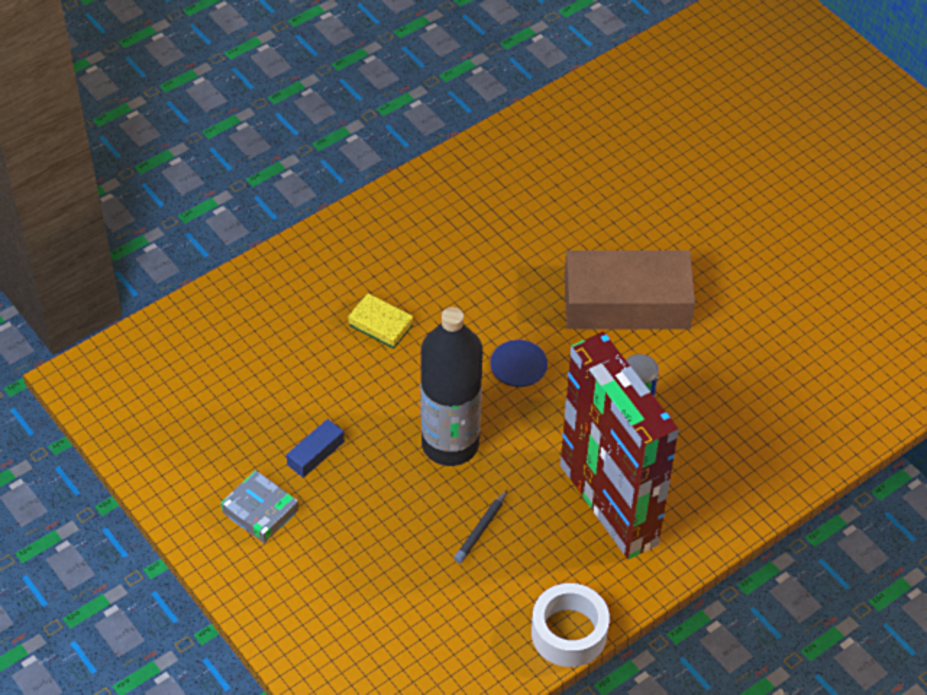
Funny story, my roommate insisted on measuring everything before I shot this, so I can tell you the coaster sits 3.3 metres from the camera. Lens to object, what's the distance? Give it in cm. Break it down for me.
Distance = 330.0 cm, as given
No estimate is needed, so the answer is 330.0 cm.
